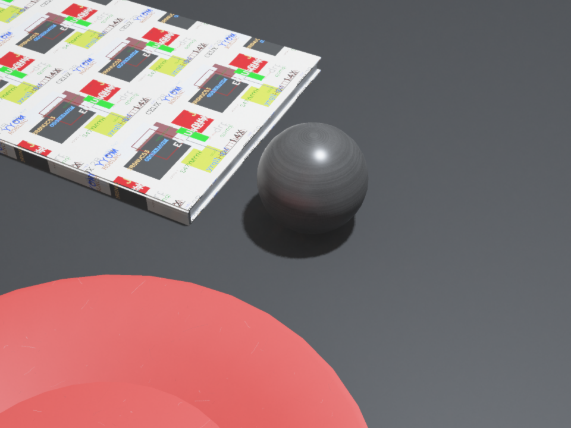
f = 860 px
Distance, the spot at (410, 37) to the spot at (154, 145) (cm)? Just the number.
20.2

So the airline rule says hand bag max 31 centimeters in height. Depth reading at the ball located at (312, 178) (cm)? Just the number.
41.1

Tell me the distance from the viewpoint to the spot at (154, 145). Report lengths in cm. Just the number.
48.5

